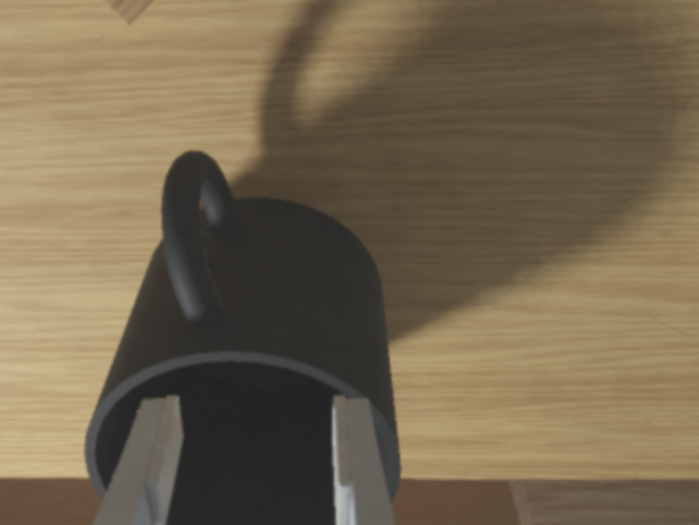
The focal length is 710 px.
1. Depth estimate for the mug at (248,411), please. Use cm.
~27.4 cm
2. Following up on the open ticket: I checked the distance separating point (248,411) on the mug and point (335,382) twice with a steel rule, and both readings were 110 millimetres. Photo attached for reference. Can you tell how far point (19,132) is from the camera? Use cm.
~24.2 cm
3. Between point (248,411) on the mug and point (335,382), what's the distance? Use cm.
11 cm
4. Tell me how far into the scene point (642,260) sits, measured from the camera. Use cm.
~28.1 cm
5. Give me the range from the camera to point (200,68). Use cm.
~23 cm
